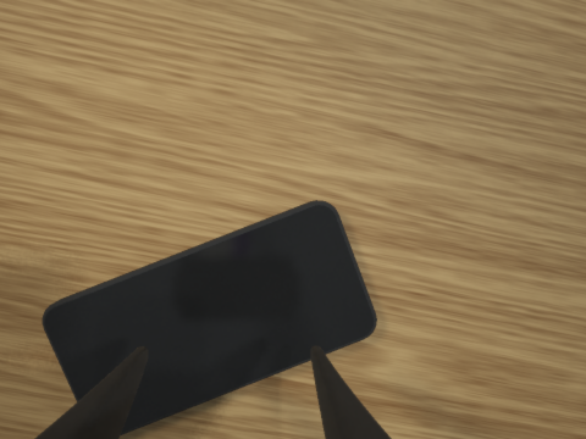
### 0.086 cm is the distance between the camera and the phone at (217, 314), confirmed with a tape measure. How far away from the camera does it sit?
It looks closer to 16.8 cm, so I'd double-check that 0.086 cm.

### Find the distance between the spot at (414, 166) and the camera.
Approx. 18.2 cm.

